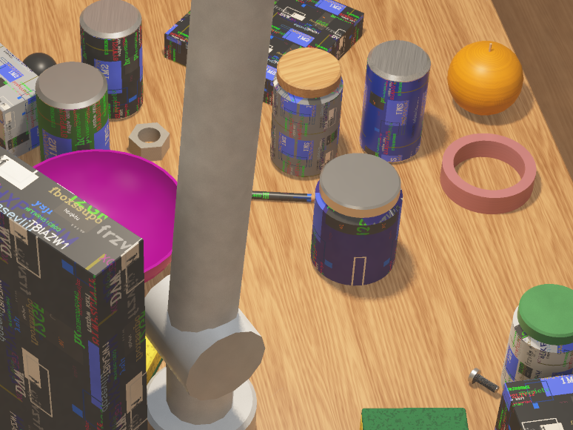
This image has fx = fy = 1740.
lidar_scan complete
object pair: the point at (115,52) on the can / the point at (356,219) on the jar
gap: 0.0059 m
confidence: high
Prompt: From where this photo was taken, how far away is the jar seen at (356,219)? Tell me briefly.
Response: Approximately 1.69 m.

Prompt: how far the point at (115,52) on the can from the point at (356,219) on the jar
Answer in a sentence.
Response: I think there's been a mix-up: it looks like 0.34 m, not 0.0059 m.

